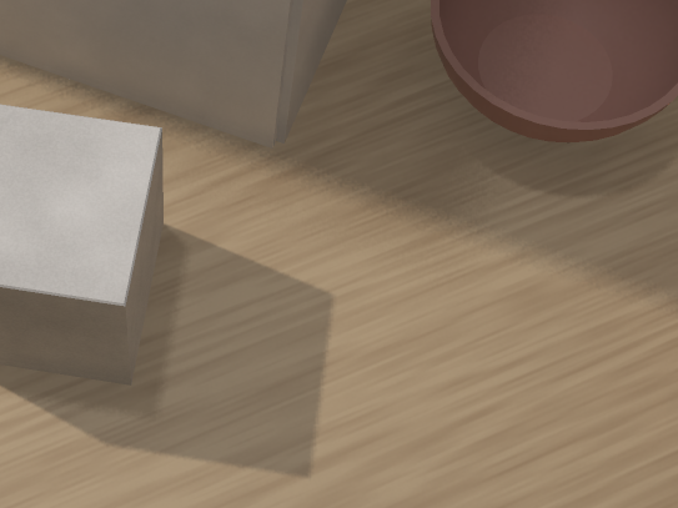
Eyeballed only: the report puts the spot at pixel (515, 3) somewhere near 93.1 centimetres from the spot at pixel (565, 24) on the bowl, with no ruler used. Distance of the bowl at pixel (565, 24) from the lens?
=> 53.4 centimetres from the camera.
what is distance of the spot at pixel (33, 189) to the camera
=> 41.4 centimetres or so.
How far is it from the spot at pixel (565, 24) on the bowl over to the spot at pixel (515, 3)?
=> About 2 centimetres, straight-line.
